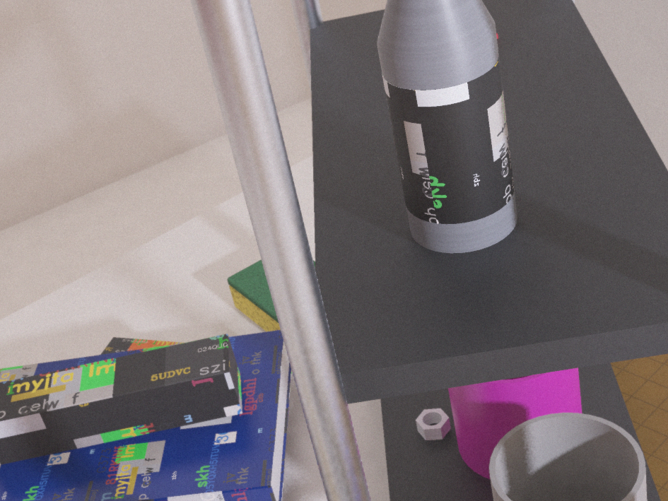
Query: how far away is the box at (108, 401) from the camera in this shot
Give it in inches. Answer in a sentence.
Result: The depth is 28.8 inches.
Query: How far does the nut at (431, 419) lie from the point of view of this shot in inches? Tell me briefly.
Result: 29.4 inches.
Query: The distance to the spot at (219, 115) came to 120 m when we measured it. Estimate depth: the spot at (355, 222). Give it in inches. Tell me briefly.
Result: 20.1 inches from the camera.
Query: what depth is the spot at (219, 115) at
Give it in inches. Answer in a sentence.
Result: I think there's been a mix-up: it looks like 120.7 inches, not 120 m.
